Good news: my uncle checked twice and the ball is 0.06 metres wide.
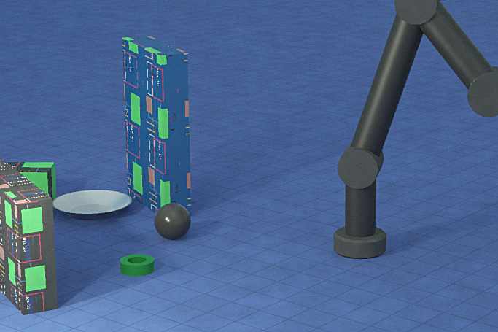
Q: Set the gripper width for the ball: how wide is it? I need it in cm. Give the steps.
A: True size = 6.0 cm (from the question)
No estimate is needed, so the answer is 6.0 cm.
